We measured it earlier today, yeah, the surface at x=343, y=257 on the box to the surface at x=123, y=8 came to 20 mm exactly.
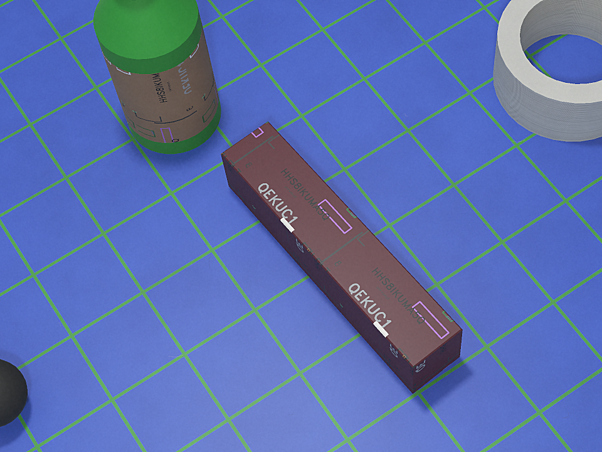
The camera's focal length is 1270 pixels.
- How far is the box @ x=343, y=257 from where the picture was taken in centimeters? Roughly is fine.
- 80 centimetres
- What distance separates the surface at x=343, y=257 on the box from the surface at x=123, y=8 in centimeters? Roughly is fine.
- That 20 mm doesn't fit this picture. I'd estimate 20 centimetres.
